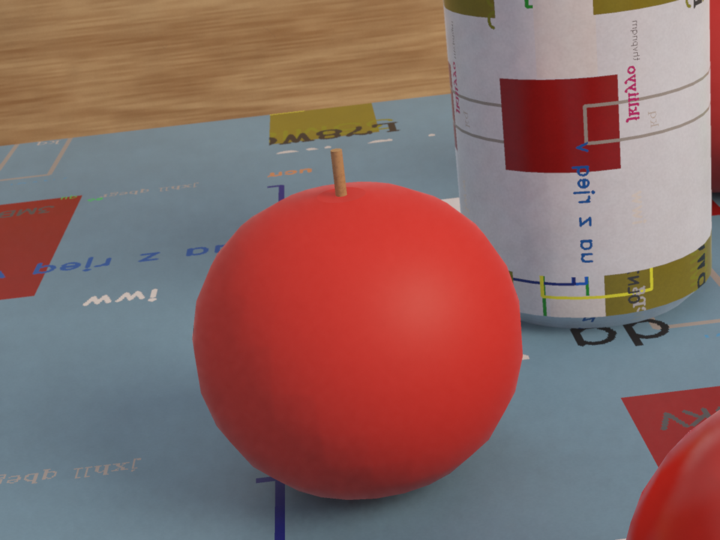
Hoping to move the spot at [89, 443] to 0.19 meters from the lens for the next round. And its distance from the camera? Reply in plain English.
The spot at [89, 443] sits about 0.338 meters away.
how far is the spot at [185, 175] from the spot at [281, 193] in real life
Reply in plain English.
I get 0.059 meters.
